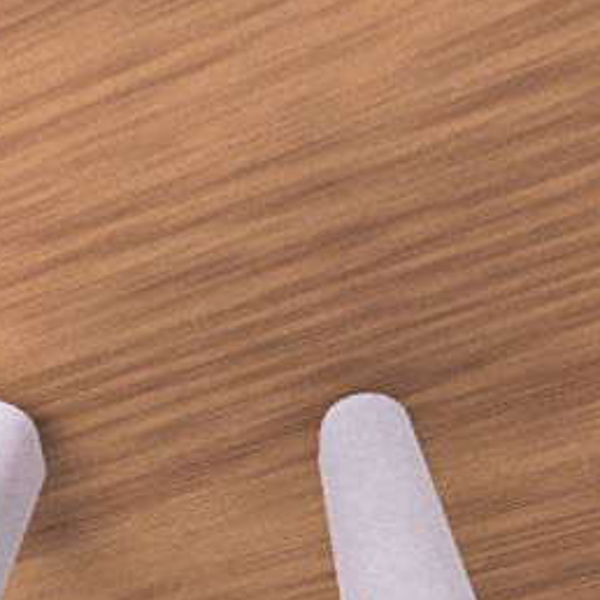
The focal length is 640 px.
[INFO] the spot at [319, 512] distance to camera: 115 mm.
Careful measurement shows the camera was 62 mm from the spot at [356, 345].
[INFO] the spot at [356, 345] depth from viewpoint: 62 mm.
